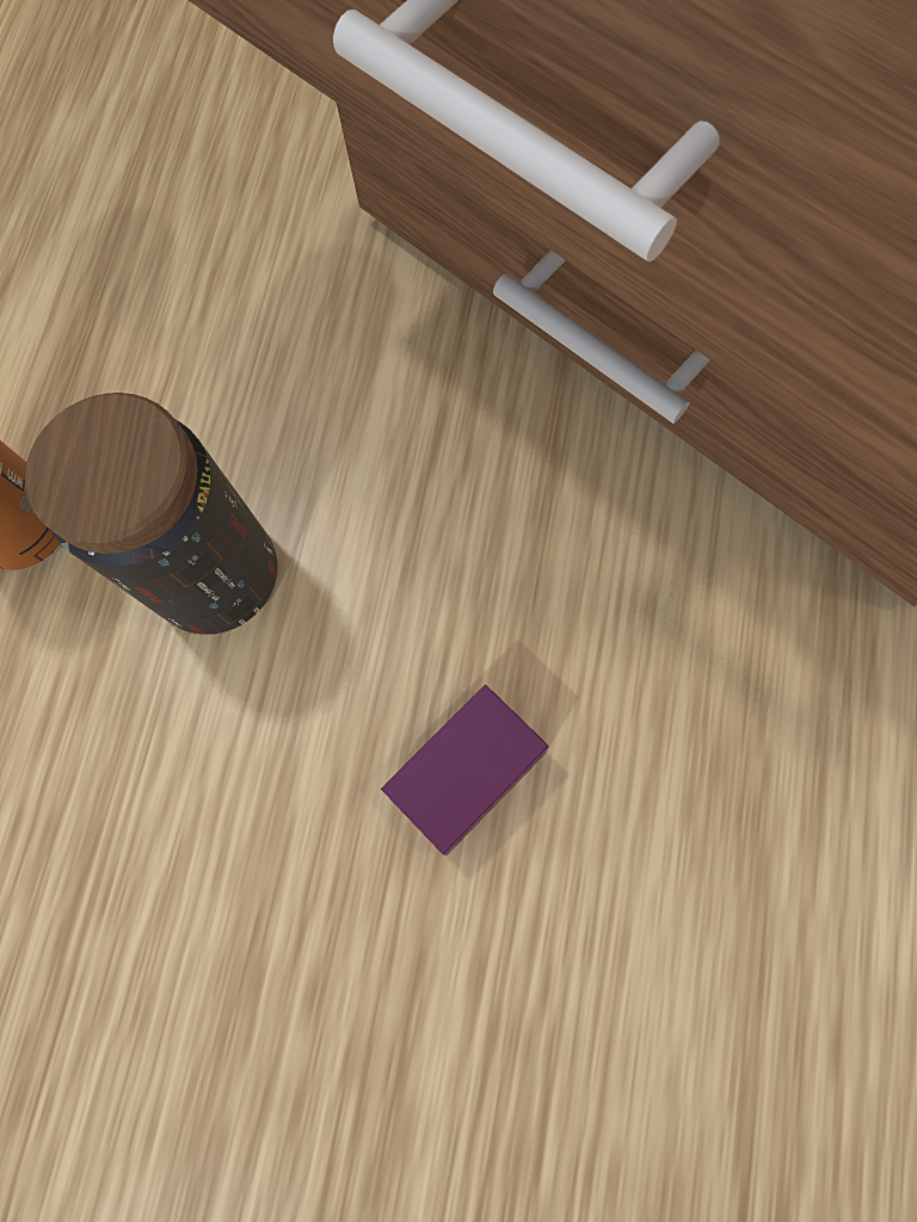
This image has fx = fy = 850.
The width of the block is 41 mm.
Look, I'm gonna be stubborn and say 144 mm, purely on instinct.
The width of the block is 41 mm.
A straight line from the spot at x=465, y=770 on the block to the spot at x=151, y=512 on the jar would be 172 mm long.
